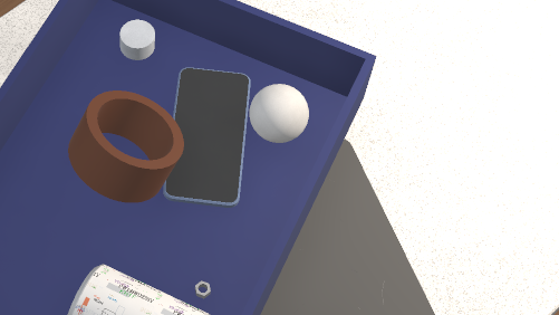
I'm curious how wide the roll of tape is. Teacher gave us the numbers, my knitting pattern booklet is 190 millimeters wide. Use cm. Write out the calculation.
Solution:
Depth ≈ 109.0 cm
Endpoints: (80, 122), (170, 172)
Span in the image = √((170 - 80)² + (172 - 122)²) = 103 px
Focal length ≈ 1200 px
Physical span = depth × span in the image / focal length = 109.0 × 103 / 1200 = 9.4 cm
